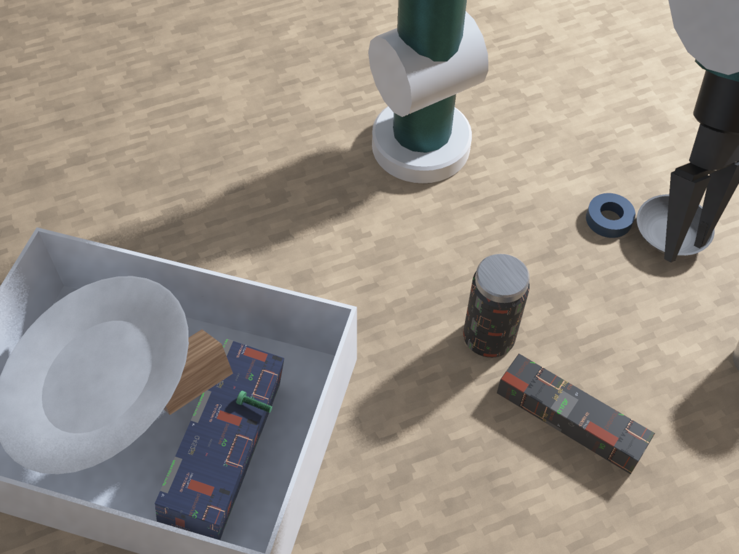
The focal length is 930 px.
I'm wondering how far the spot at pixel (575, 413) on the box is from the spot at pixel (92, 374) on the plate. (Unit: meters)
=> The distance is about 0.549 m.
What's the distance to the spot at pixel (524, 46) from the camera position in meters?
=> It's roughly 1.482 m from the lens.
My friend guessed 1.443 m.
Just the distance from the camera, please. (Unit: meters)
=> I'd say 1.482 m.
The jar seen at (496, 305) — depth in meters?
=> Roughly 1.062 m from the viewpoint.
